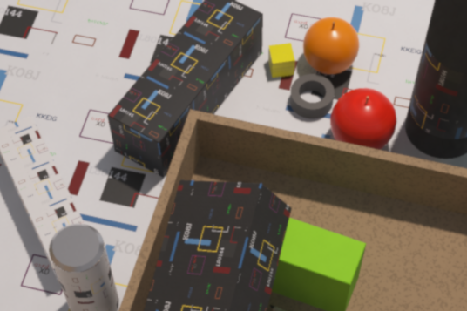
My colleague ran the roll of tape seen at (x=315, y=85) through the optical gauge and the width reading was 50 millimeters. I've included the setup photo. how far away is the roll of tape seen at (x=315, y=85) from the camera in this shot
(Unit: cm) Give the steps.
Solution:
Physical size = 5.0 cm, as given
Endpoints: (290, 96), (333, 96)
Apparent size = 333 - 290 = 43 px
Focal length ≈ 990 px
Distance from the camera = focal length × physical size / apparent size = 990 × 5.0 / 43 = 115.1 cm
